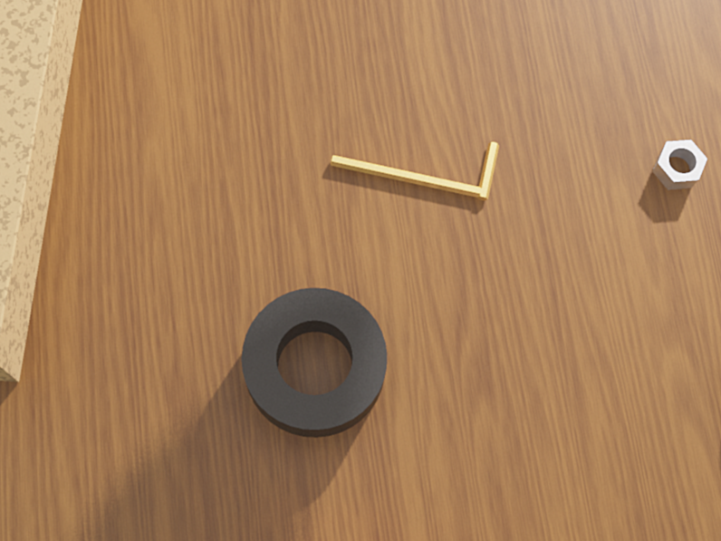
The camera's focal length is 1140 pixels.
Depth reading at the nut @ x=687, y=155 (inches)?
20.6
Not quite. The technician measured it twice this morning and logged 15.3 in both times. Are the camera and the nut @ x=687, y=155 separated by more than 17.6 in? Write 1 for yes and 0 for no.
0
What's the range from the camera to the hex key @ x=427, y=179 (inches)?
15.1
